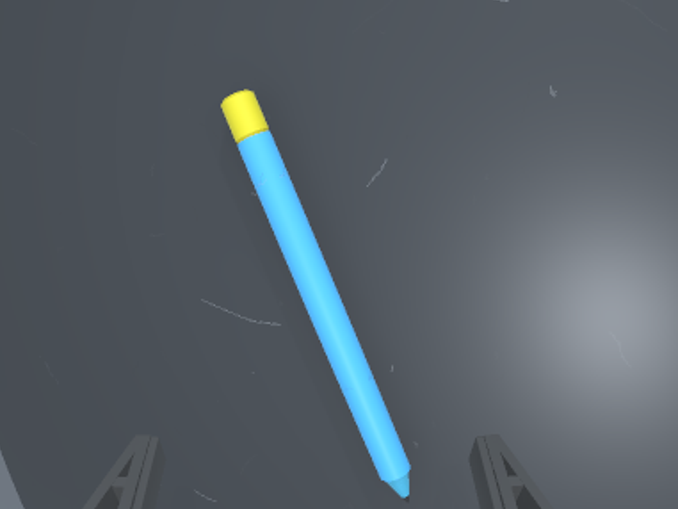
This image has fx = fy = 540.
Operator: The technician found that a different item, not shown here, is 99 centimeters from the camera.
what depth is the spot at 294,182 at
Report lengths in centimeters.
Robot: 16.3
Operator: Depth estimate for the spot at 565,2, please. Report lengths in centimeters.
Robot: 13.3
